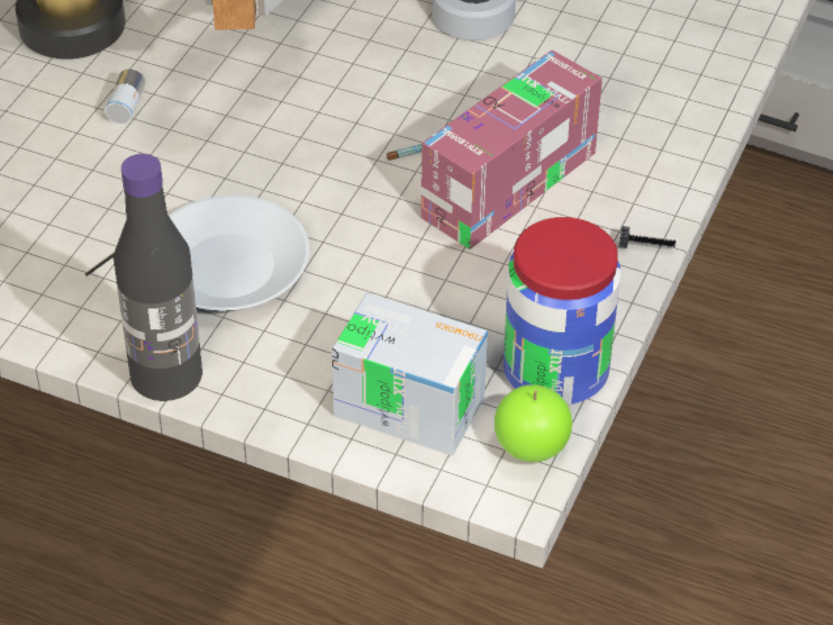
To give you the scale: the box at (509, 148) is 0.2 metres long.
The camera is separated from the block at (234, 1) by 1.73 metres.
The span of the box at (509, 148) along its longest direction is 0.2 metres.
